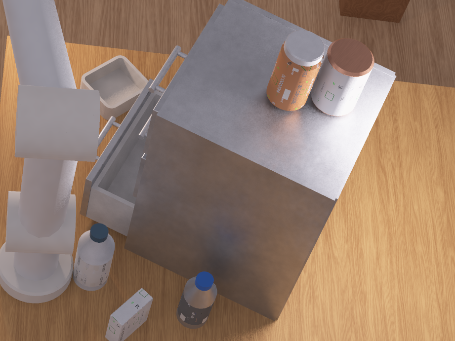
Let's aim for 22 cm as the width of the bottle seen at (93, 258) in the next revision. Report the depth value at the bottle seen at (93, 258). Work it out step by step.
Actual size ≈ 6.1 cm
Endpoints: (76, 253), (112, 260)
Size in the image = √((112 − 76)² + (260 − 253)²) = 37 px
Focal length ≈ 1230 px
Distance = focal length × actual size / size in the image = 1230 × 6.1 / 37 = 202.8 cm
